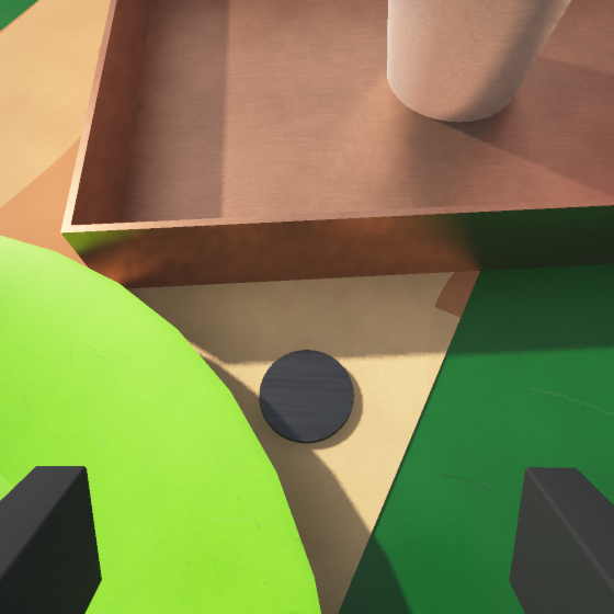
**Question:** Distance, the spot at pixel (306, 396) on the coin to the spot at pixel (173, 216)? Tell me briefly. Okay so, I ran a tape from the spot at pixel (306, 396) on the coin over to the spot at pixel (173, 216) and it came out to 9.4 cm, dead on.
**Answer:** It's 9.4 cm.

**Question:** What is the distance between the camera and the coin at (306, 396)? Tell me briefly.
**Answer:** 16.9 cm from the camera.

